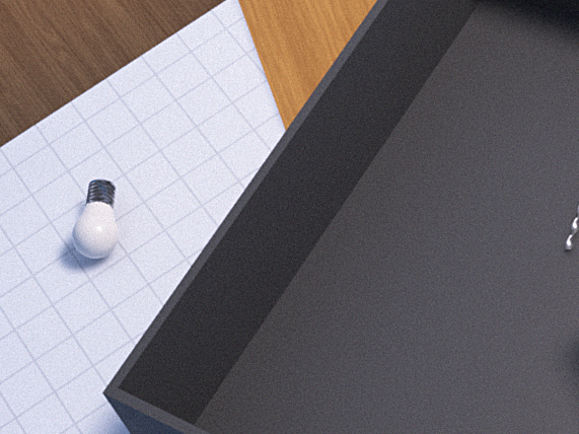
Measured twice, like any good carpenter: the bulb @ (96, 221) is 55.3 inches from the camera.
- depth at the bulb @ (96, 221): 55.3 inches.
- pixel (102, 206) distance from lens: 55.8 inches.
